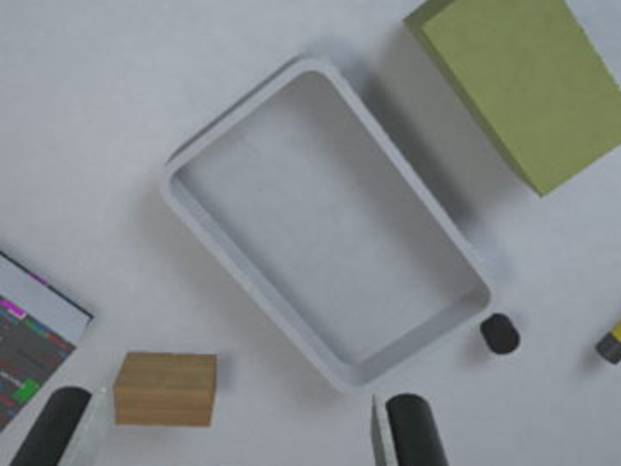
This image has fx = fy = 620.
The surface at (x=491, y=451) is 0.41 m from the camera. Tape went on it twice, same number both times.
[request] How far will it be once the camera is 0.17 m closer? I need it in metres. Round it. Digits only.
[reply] 0.24
